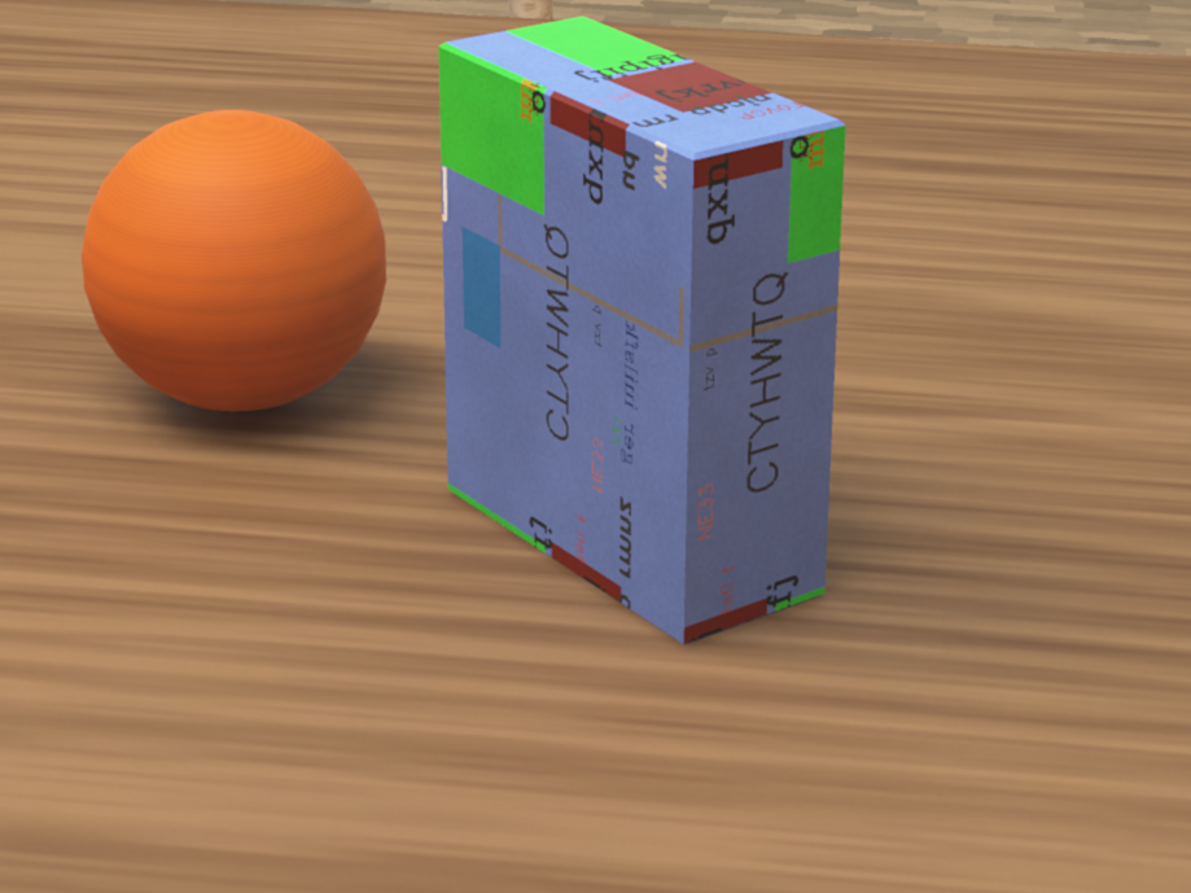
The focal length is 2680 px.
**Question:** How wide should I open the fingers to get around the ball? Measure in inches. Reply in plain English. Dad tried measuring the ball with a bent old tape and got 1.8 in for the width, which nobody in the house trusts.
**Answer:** roughly 2.2 in

